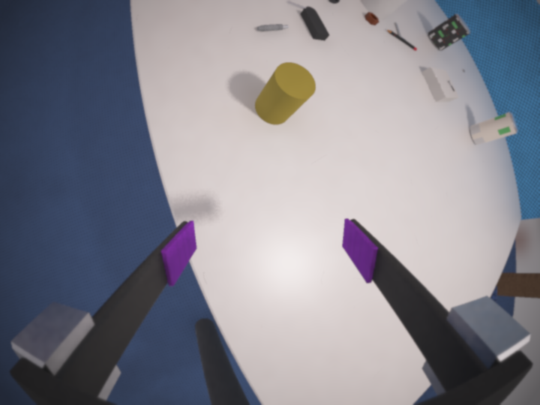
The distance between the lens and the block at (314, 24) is 266 mm.
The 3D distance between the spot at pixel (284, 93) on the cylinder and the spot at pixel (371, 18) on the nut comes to 350 mm.
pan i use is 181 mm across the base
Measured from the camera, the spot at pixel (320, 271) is 237 mm away.
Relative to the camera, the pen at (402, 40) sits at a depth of 371 mm.
